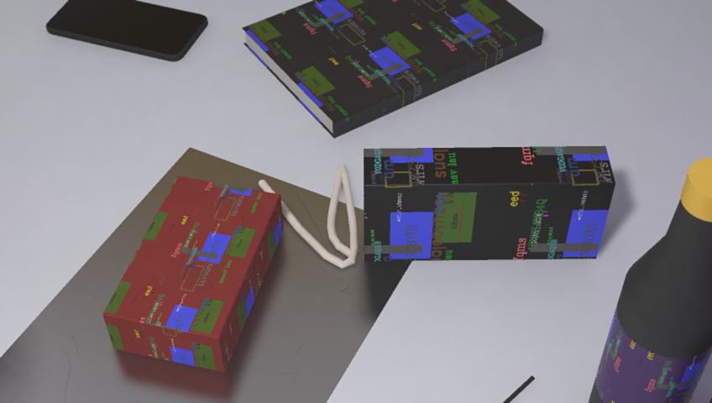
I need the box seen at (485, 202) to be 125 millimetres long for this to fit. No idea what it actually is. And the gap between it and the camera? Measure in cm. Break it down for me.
Actual size ≈ 18.0 cm
Edges: (363, 205), (610, 202)
Apparent size = √((610 - 363)² + (205 - 202)²) = 247 px
Focal length ≈ 990 px
Depth = focal length × actual size / apparent size = 990 × 18.0 / 247 = 72.1 cm
